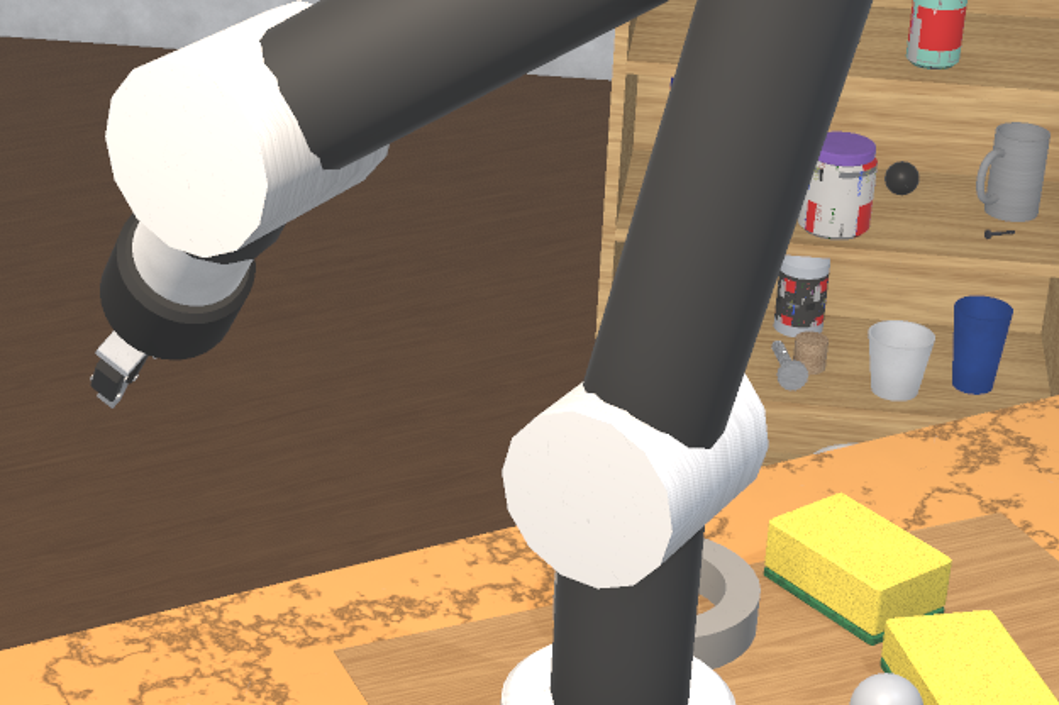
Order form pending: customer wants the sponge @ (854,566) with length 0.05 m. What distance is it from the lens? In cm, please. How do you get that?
True size ≈ 10.2 cm
Opposite edges: (773, 519), (931, 614)
Size in pixels = sqrt((931 - 773)^2 + (614 - 519)^2) = 184 px
Focal length ≈ 2370 px
Depth = focal length * true size / size in pixels = 2370 * 10.2 / 184 = 131.4 cm
